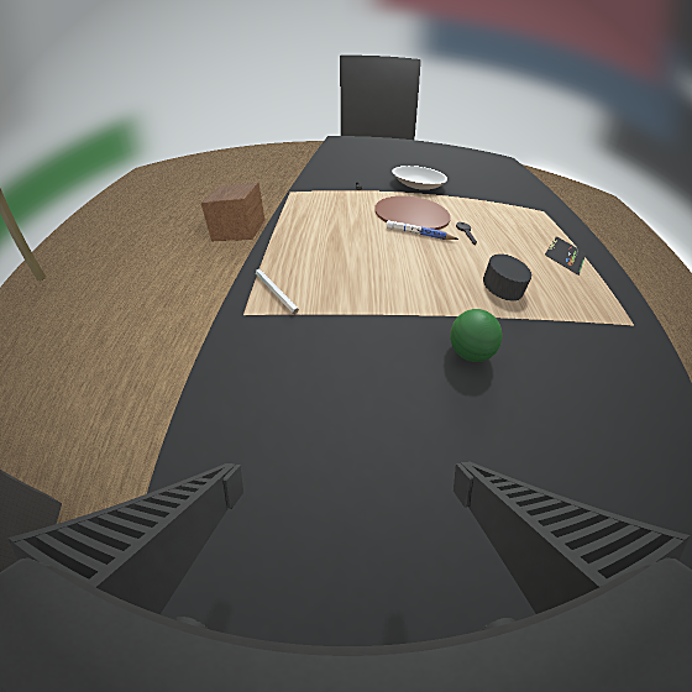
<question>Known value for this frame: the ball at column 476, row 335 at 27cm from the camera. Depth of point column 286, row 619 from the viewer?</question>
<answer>around 15.8cm</answer>
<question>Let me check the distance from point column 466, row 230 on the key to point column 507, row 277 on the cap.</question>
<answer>around 17.2cm</answer>
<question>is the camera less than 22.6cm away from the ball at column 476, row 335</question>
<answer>no</answer>
